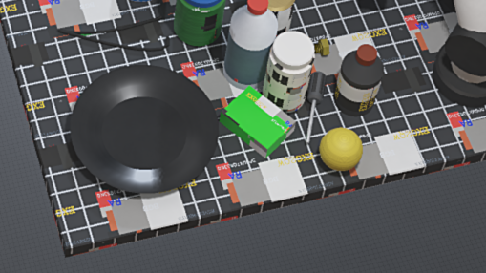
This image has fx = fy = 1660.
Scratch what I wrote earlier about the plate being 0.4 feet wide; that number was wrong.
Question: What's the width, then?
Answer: Roughly 0.7 feet.

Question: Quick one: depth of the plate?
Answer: I'd estimate 8.1 feet.

